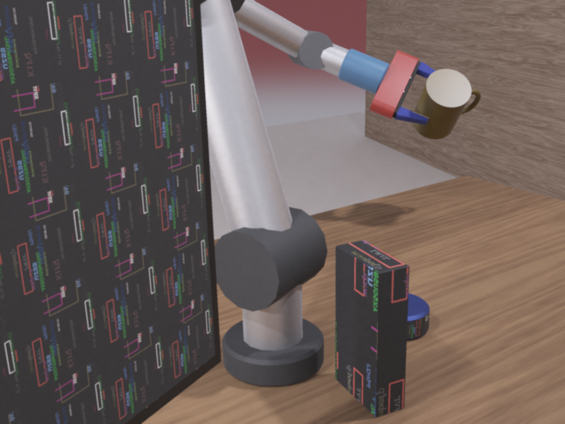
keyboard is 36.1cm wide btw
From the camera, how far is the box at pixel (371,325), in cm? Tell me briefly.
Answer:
71.4cm from the camera.
